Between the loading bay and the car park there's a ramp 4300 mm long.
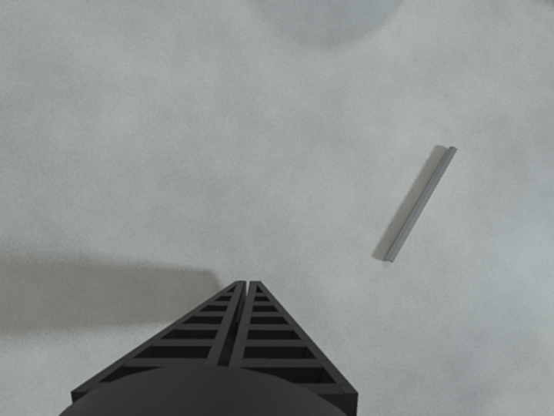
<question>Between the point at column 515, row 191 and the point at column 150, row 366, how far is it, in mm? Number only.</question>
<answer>154</answer>
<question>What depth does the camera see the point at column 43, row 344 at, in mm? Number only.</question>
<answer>107</answer>
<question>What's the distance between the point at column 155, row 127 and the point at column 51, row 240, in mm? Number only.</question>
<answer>53</answer>
